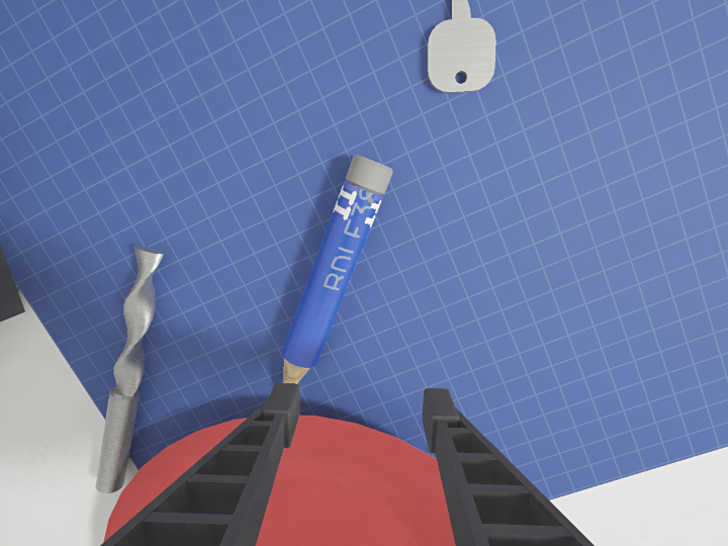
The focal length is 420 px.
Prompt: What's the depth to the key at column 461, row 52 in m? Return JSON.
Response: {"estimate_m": 0.138}

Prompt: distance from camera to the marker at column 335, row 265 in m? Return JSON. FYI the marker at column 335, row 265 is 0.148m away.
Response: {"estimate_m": 0.148}

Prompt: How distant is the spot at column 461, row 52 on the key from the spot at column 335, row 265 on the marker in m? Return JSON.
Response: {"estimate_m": 0.082}

